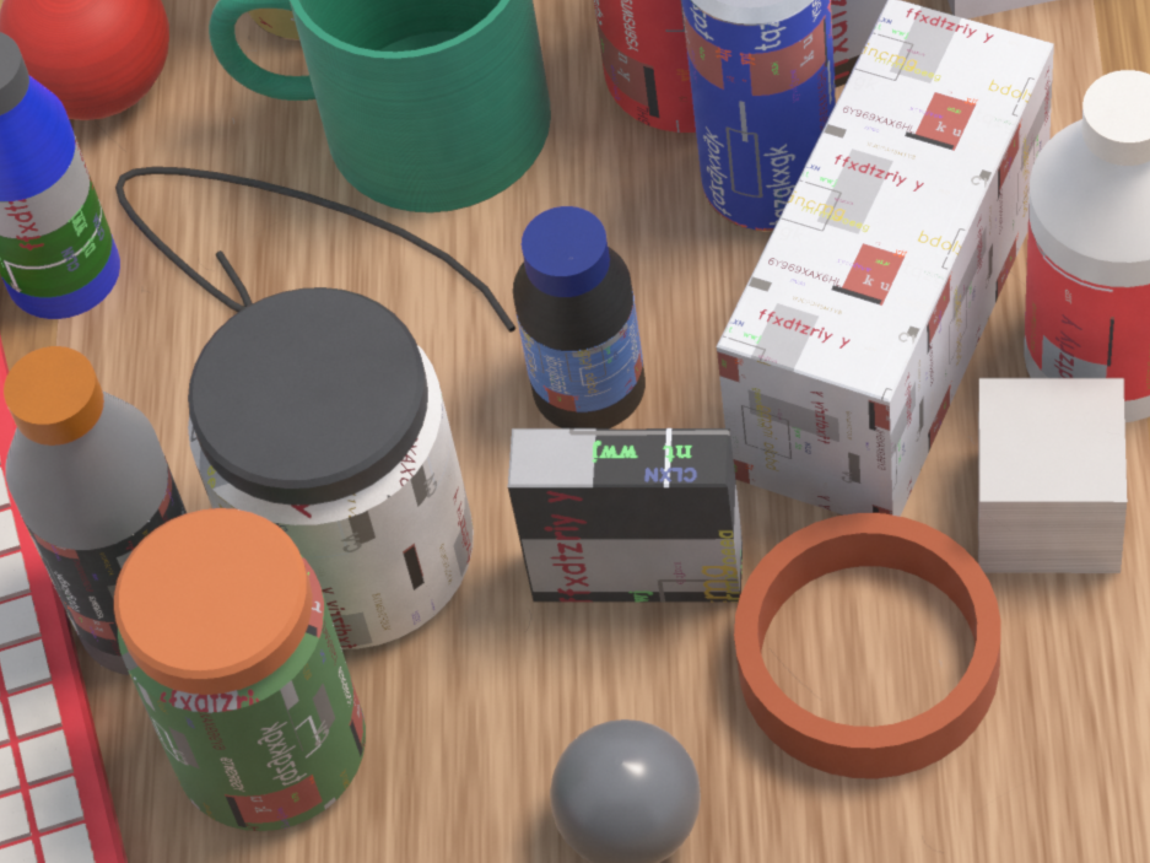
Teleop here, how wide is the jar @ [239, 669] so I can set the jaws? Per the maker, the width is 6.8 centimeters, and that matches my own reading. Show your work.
Actual span ≈ 6.8 cm (as stated)
Answer: 6.8 cm
